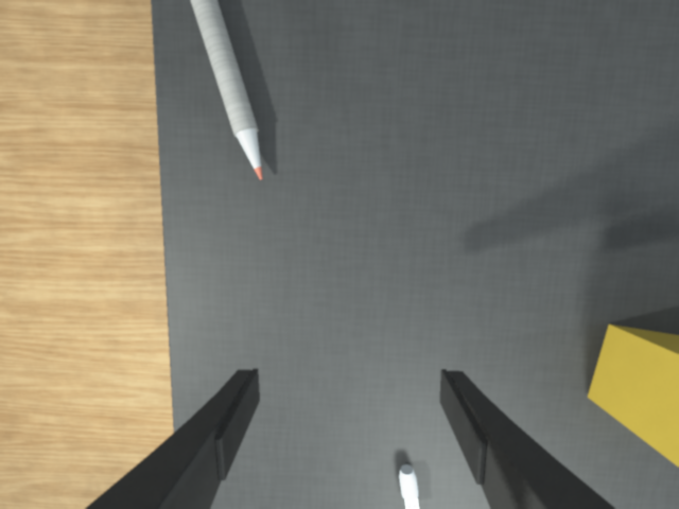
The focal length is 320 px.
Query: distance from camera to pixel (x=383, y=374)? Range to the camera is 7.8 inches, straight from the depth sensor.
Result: 7.8 inches
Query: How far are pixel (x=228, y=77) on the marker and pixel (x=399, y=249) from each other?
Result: ~5.1 inches
